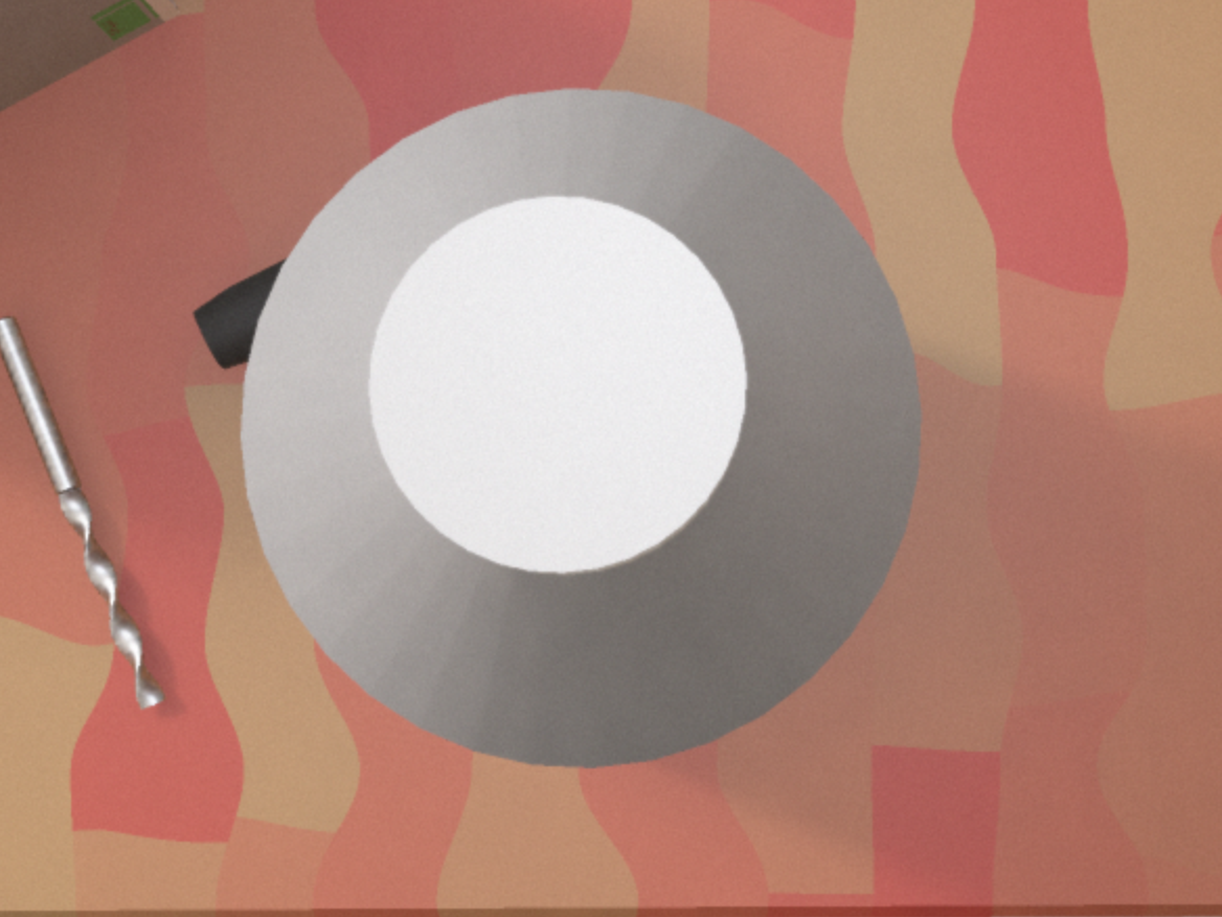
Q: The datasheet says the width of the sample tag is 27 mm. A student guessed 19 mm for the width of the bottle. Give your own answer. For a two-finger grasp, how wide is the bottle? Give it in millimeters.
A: 65 mm or so.
